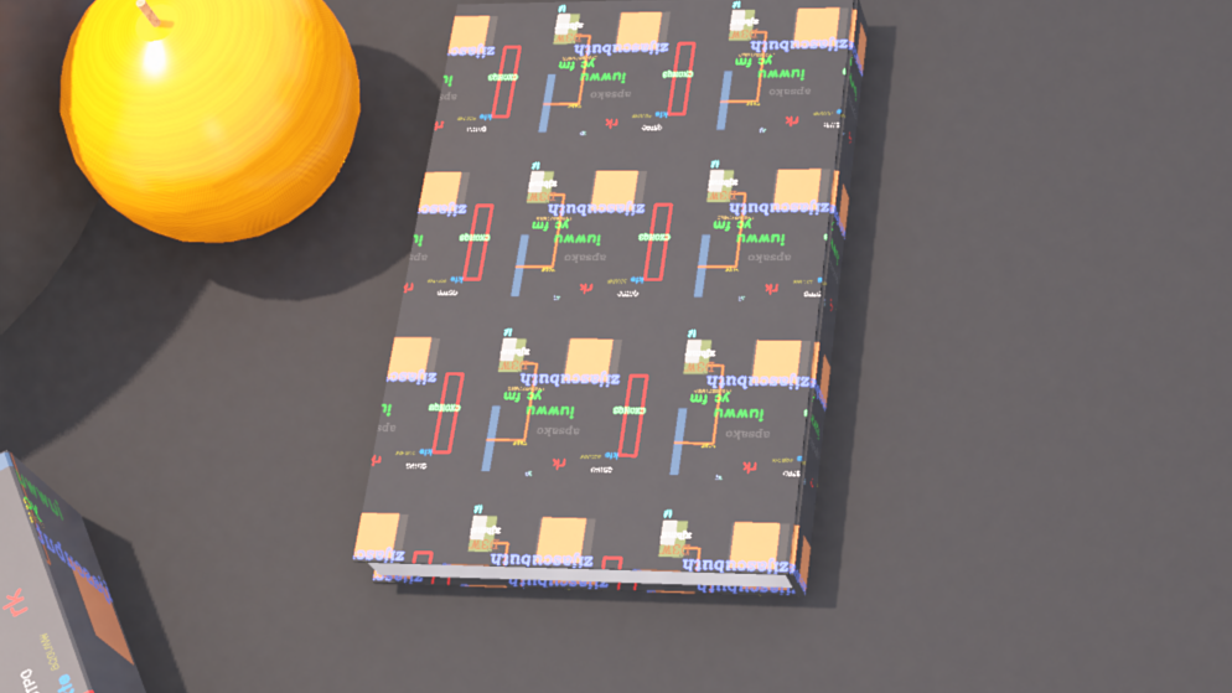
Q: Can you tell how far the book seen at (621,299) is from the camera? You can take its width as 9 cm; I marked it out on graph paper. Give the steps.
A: Actual size ≈ 9.0 cm (as stated)
Edges: (408, 266), (835, 313)
Size in pixels = √((835 − 408)² + (313 − 266)²) = 430 px
Focal length ≈ 2690 px
Depth = focal length × actual size / size in pixels = 2690 × 9.0 / 430 = 56.3 cm
